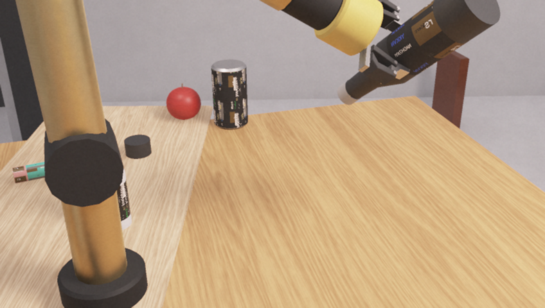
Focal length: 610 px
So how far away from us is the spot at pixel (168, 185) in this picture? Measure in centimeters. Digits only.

97.2

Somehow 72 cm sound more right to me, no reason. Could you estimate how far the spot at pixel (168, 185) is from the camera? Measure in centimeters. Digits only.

97.2

